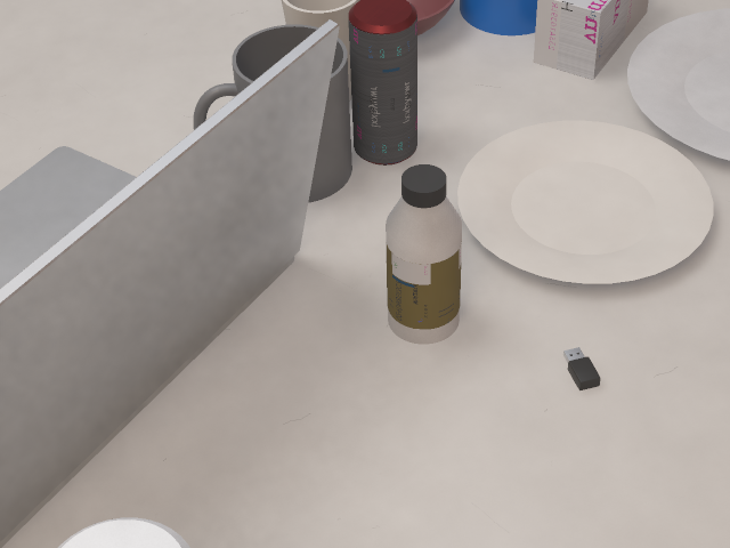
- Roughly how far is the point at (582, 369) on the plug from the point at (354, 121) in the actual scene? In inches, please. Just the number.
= 11.8
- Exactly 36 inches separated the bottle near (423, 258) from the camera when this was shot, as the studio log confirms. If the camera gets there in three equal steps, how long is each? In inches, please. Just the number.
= 12
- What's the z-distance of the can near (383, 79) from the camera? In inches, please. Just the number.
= 41.7
